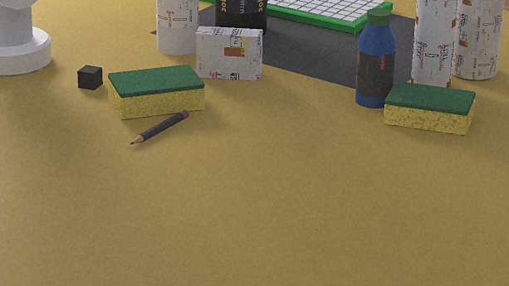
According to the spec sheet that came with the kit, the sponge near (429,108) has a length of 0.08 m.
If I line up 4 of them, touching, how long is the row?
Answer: 0.32 m.
